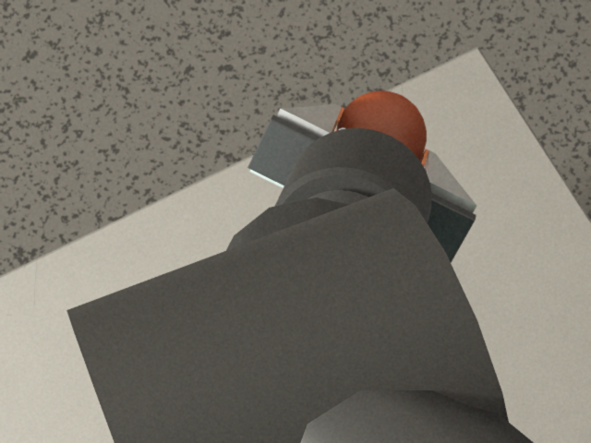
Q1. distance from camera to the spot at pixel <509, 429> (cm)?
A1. about 44.3 cm

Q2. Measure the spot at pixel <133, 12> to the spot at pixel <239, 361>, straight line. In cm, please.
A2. about 133.3 cm

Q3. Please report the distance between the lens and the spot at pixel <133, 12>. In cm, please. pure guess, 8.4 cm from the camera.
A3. about 173.6 cm

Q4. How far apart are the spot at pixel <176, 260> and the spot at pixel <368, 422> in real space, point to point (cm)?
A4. about 53.4 cm

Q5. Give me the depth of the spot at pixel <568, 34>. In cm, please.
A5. about 172.7 cm

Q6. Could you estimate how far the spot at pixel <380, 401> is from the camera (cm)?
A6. about 43.8 cm

